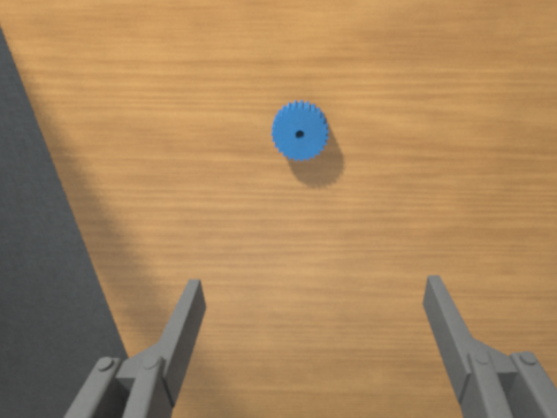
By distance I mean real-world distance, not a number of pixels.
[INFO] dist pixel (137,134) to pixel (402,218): 28.3 cm
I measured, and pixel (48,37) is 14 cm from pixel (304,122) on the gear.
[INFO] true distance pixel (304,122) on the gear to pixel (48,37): 14 cm
